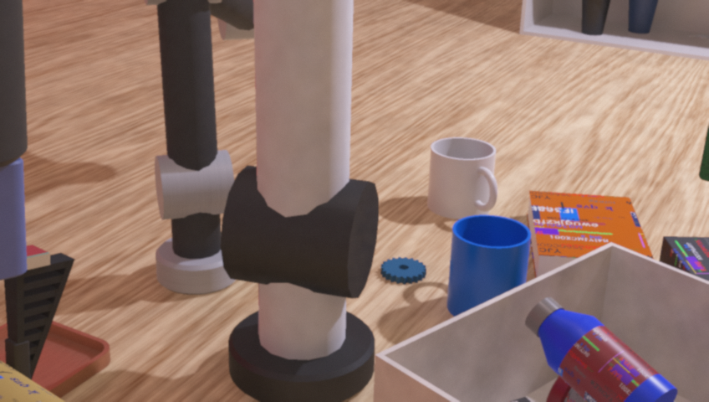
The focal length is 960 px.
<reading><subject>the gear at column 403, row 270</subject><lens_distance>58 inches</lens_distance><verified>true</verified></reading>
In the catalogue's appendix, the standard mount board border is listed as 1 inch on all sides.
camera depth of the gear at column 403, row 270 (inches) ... 58
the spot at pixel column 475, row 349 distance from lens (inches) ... 42
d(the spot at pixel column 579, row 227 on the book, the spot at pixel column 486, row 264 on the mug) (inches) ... 12
